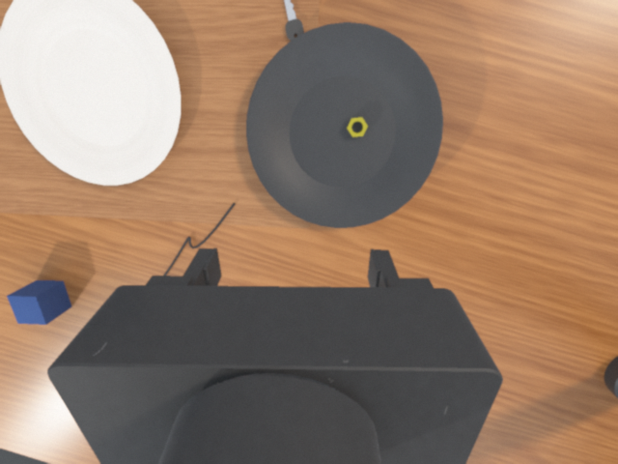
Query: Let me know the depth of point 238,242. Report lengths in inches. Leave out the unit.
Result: 16.7
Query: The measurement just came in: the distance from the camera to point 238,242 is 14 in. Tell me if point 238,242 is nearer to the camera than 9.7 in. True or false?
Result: False
